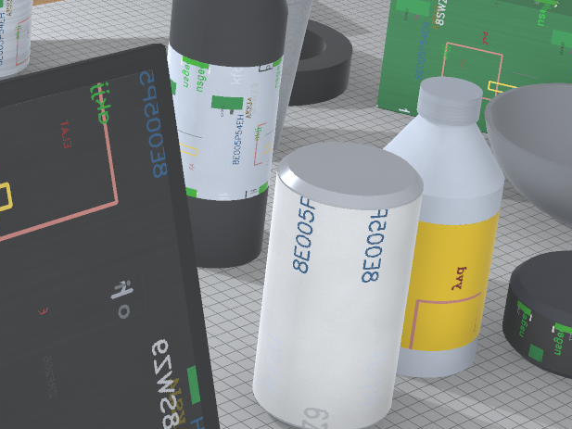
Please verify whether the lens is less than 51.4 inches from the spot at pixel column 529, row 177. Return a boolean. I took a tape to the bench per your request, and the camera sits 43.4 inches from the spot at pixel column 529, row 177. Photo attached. true
